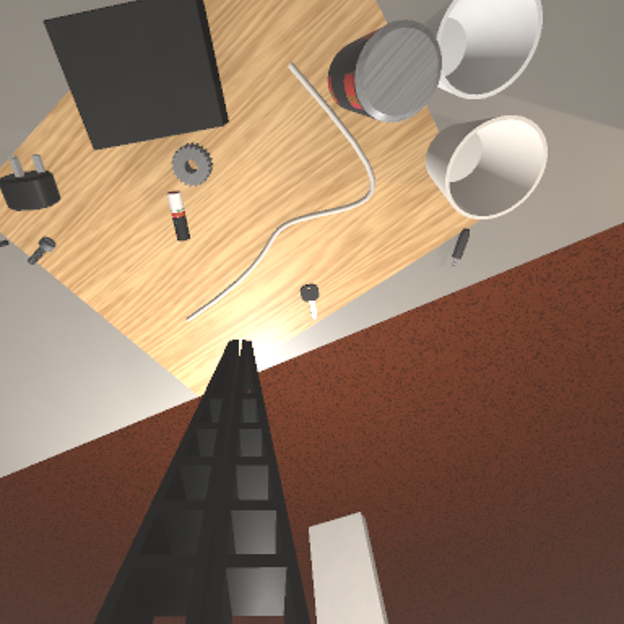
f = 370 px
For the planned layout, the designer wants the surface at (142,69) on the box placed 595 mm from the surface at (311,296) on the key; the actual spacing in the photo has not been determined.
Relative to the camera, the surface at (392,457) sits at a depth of 1651 mm.
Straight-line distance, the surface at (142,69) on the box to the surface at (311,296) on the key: 276 mm.
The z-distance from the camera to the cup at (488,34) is 314 mm.
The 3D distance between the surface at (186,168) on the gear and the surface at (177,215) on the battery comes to 49 mm.
